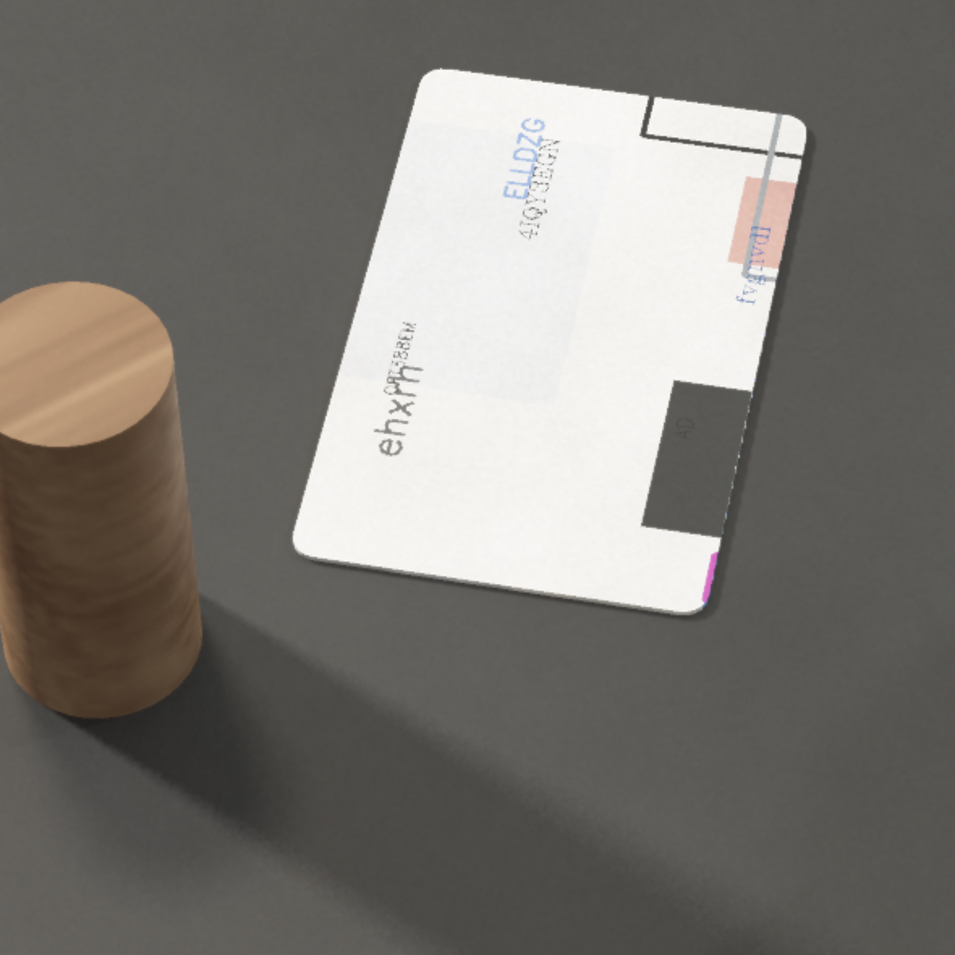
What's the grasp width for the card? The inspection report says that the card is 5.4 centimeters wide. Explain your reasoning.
True size ≈ 5.4 cm, as given
There's nothing to calculate: the width is 5.4 cm.
